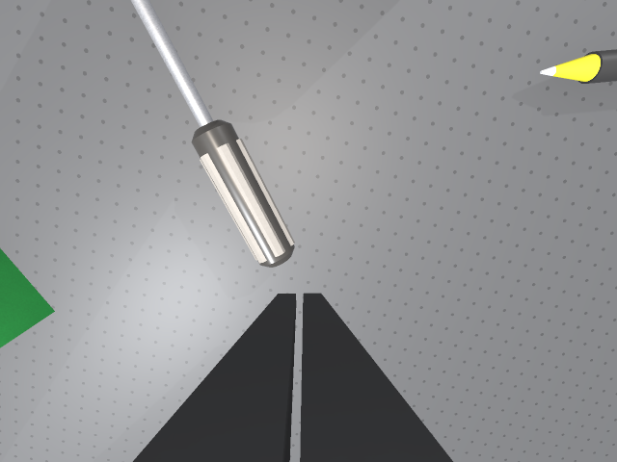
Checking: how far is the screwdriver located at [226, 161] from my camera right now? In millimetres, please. 120 millimetres
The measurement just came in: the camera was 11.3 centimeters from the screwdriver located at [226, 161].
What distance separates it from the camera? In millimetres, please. 113 millimetres
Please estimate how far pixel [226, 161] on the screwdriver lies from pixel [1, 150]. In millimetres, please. 98 millimetres
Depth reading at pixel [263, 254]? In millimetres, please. 124 millimetres
